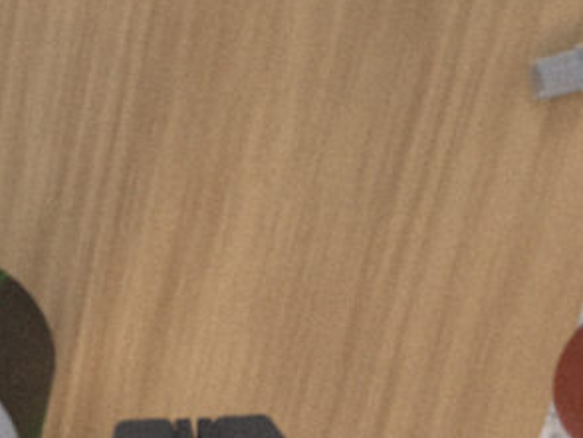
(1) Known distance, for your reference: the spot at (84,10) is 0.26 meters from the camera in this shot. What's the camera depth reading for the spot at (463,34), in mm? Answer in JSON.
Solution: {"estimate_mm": 281}
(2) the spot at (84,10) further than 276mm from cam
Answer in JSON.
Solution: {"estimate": false}
